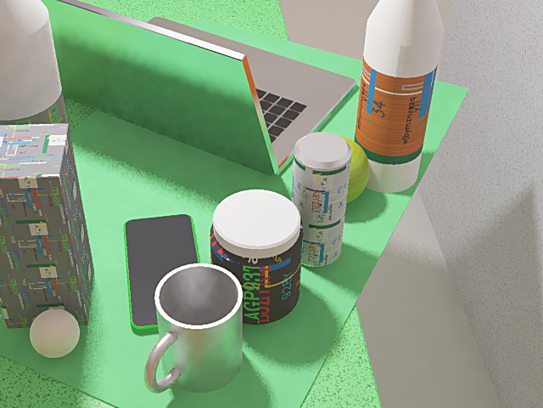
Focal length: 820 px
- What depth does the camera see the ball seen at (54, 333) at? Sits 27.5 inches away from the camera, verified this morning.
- 27.5 inches
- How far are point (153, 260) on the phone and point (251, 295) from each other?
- about 5.1 inches
